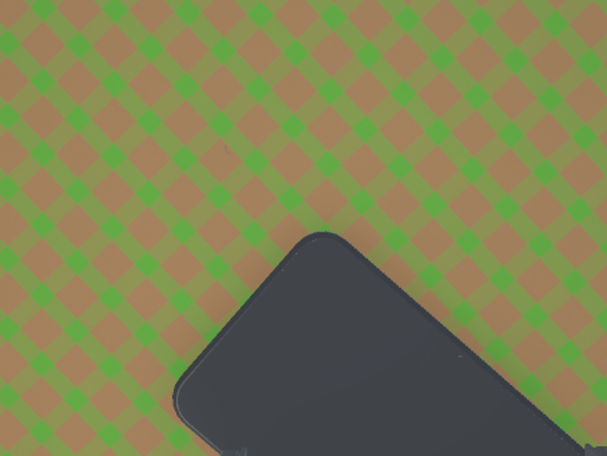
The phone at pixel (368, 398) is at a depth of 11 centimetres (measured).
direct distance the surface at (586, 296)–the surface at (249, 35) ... 9 centimetres
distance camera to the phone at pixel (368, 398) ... 11 centimetres
